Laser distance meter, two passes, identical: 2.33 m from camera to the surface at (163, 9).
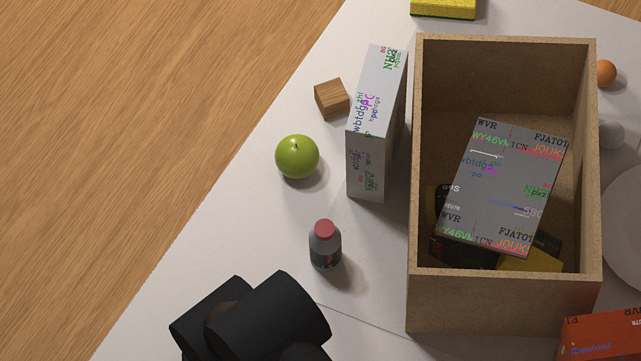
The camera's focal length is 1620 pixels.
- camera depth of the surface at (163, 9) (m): 2.33
